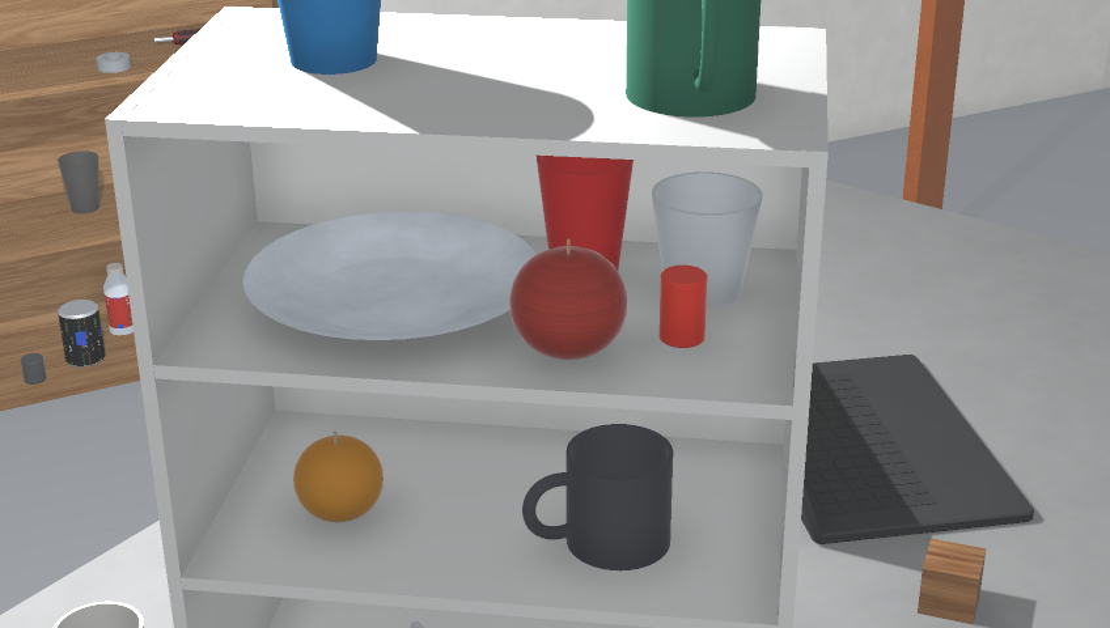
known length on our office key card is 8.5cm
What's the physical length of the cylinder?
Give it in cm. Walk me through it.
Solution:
Distance from the camera ≈ 115.3 cm
Opposite edges: (683, 266), (683, 347)
Size in the image = 347 − 266 = 81 px
Focal length ≈ 1680 px
True size = distance from the camera × size in the image / focal length = 115.3 × 81 / 1680 = 5.6 cm
